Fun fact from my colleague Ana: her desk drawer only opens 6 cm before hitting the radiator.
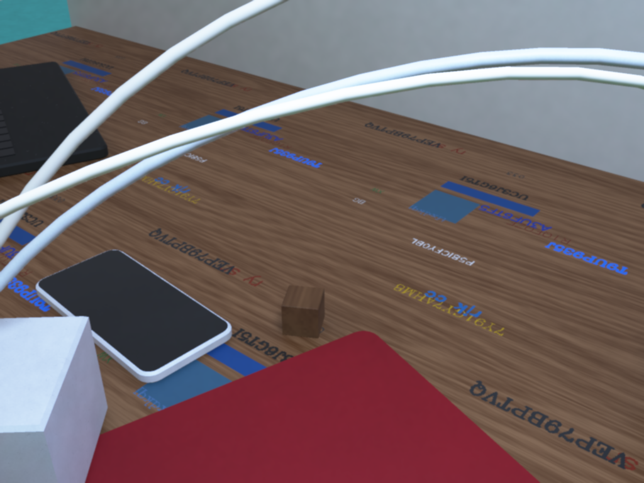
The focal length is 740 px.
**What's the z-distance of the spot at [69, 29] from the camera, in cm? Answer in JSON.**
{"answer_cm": 110.5}

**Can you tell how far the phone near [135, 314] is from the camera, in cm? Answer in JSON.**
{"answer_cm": 48}

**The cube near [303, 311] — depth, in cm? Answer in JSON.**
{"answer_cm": 46.1}

